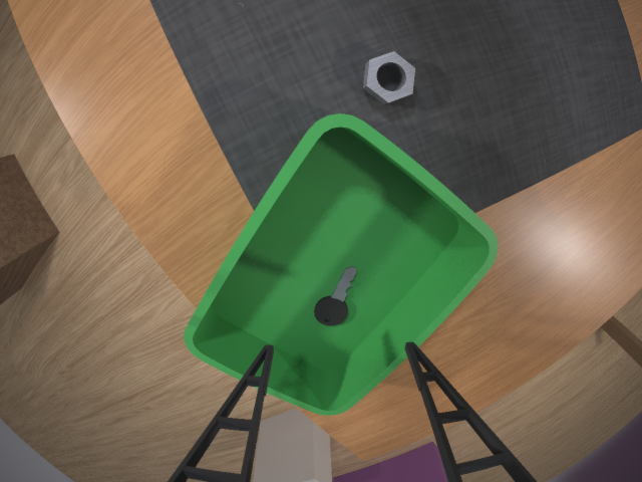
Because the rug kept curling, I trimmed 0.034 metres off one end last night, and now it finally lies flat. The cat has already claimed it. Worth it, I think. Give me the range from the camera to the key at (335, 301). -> Approximately 0.206 metres.
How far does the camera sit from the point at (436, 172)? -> Approximately 0.182 metres.
